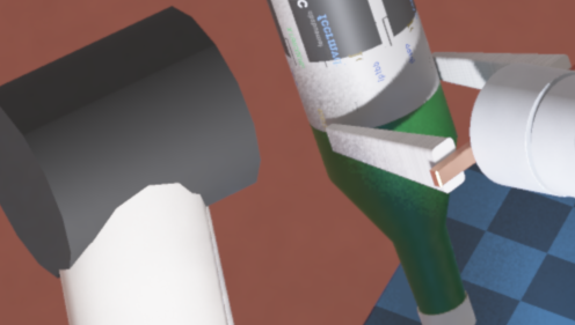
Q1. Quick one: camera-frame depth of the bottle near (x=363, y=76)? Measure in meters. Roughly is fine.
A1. 1.7 m

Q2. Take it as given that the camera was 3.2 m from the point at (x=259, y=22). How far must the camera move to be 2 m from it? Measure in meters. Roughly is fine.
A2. 1.2 m

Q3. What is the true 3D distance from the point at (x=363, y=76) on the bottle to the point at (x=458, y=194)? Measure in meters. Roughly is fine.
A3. 0.3 m

